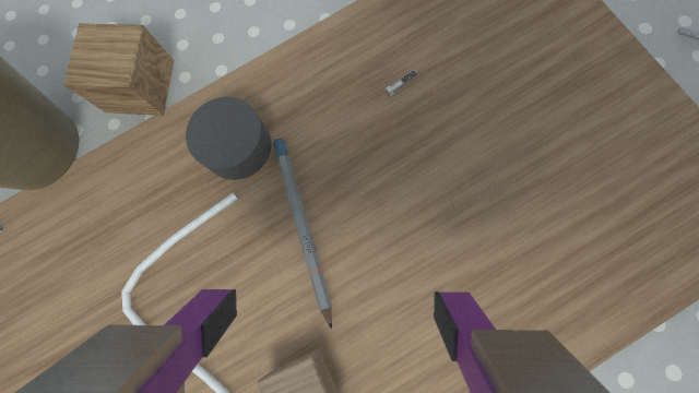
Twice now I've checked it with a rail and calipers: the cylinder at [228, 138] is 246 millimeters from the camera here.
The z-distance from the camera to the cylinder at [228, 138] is 246 millimeters.
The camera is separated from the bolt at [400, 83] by 268 millimeters.
